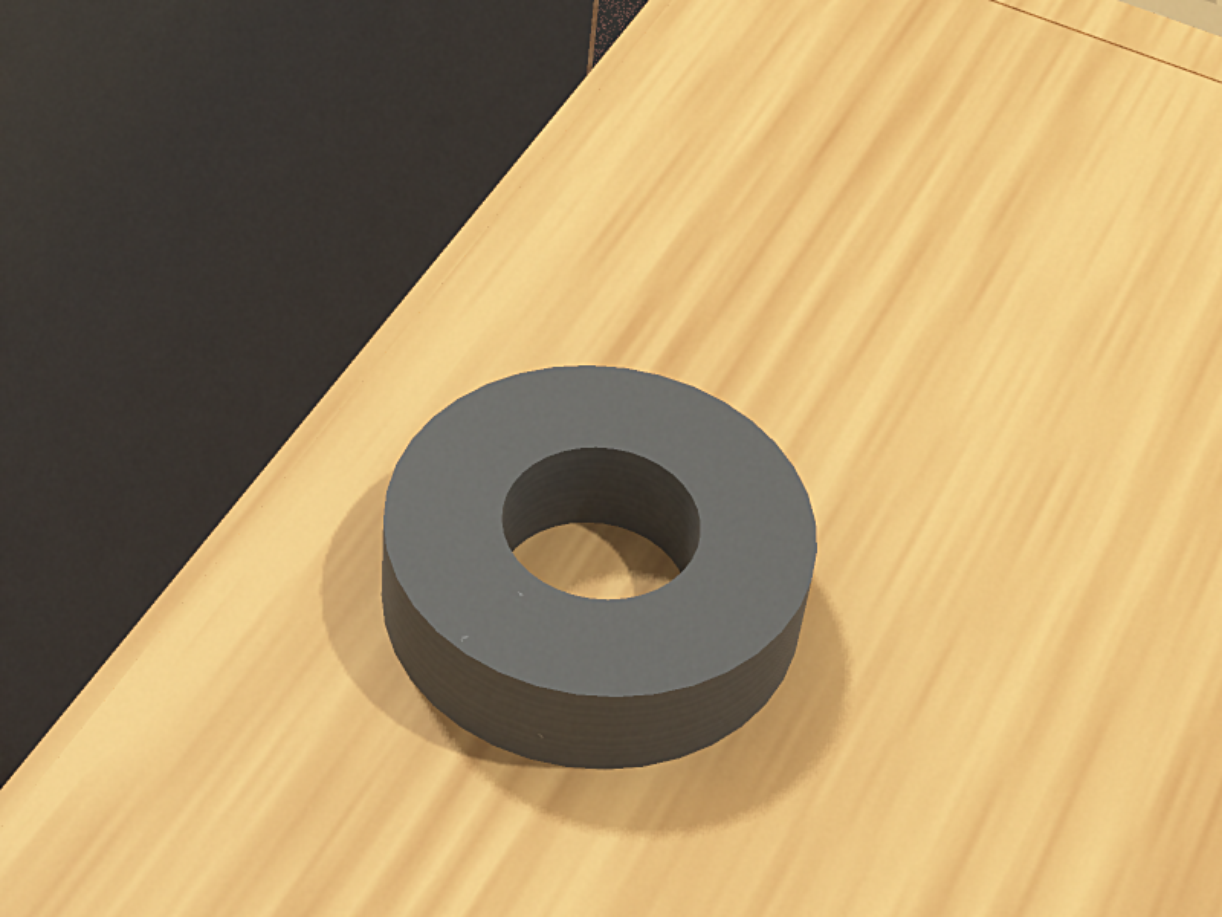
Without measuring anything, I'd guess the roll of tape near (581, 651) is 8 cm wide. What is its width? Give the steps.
Distance ≈ 38.9 cm
Endpoints: (384, 525), (804, 609)
Span in the image = √((804 − 384)² + (609 − 525)²) = 428 px
Focal length ≈ 2470 px
Real span = distance × span in the image / focal length = 38.9 × 428 / 2470 = 6.7 cm
